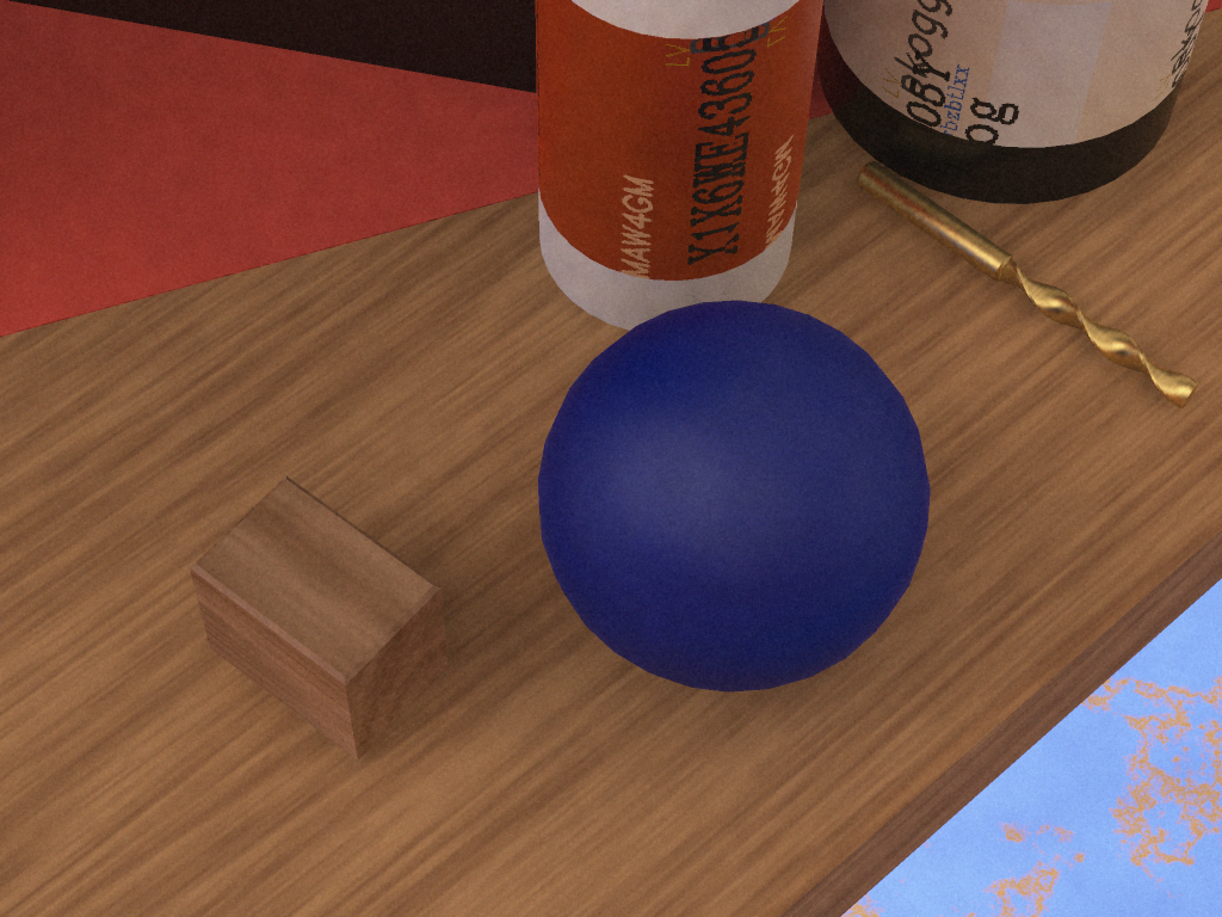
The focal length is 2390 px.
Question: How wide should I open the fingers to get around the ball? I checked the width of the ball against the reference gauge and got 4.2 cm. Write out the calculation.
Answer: True size ~ 4.2 cm (your figure)
There's nothing to calculate: the width is 4.2 cm.
